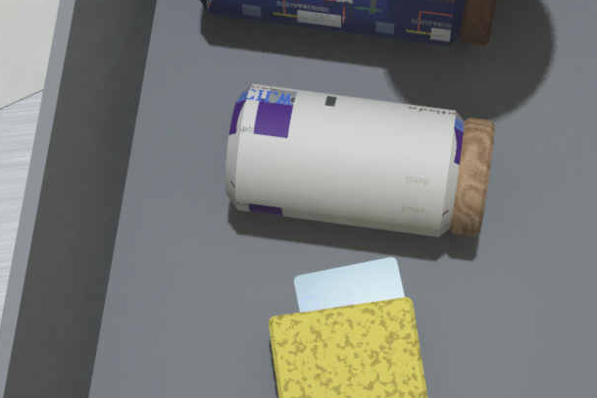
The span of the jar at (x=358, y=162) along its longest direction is 5 in.
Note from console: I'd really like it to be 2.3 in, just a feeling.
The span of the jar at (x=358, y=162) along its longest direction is 5 in.
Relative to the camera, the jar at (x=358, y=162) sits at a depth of 29.5 in.
